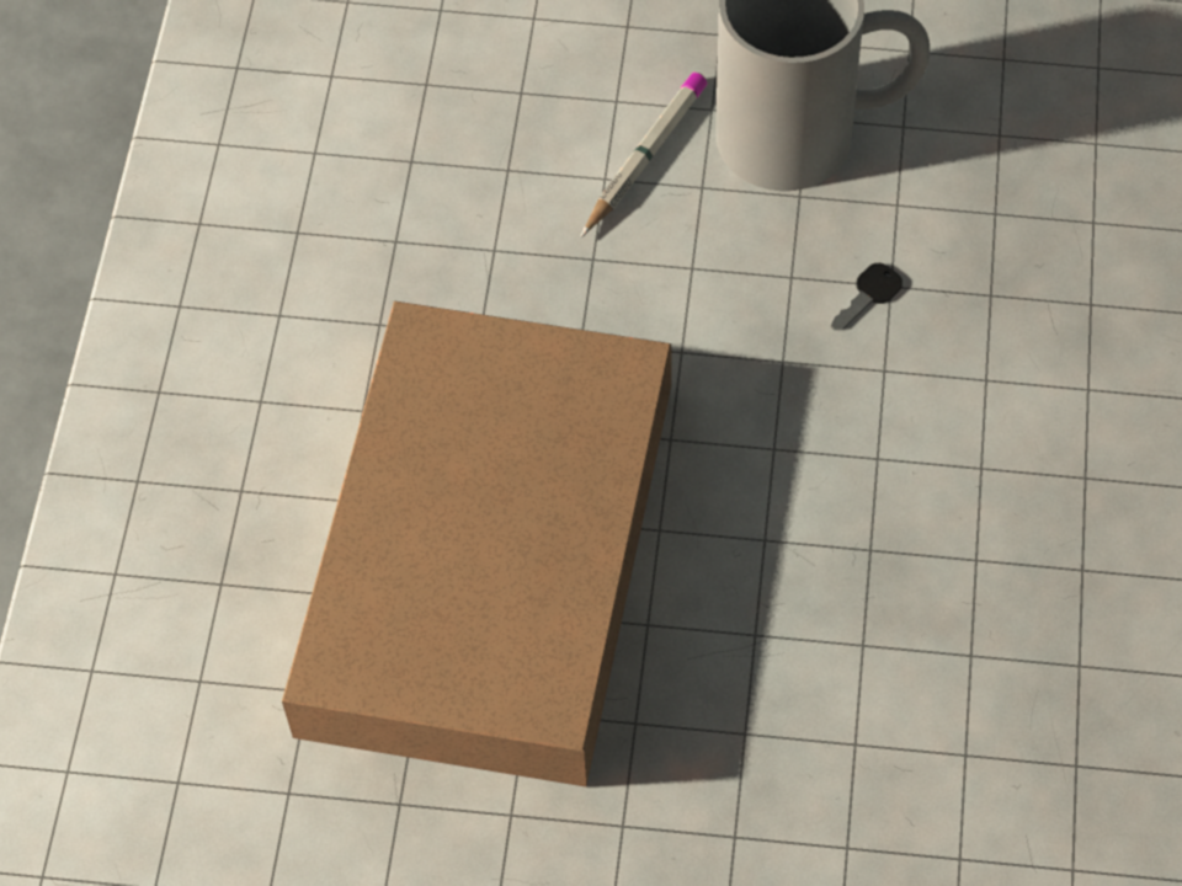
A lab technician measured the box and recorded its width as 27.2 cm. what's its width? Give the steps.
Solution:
Real size = 27.2 cm (as stated)
So the width is 27.2 cm.
